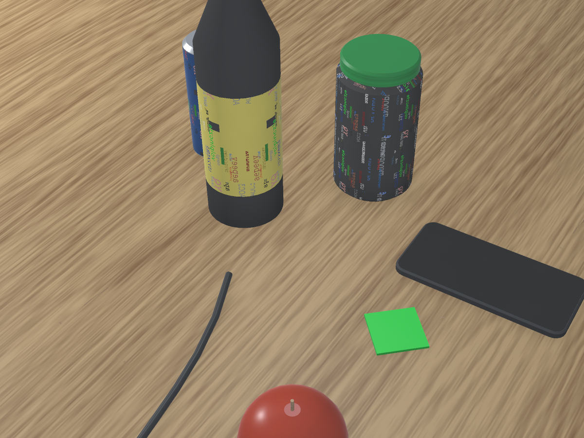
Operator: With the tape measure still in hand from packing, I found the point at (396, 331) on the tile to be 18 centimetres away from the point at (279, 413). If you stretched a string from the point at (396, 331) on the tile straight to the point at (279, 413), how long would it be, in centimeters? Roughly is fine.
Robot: 18 centimetres.
